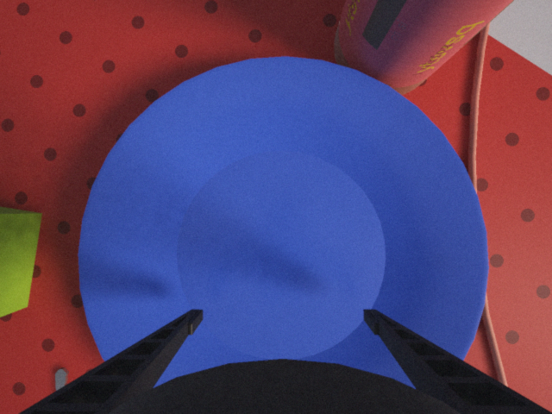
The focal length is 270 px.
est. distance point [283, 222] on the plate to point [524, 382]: 0.186 meters
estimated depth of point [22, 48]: 0.183 meters
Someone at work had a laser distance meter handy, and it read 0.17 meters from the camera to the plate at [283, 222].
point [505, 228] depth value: 0.171 meters
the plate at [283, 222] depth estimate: 0.17 meters
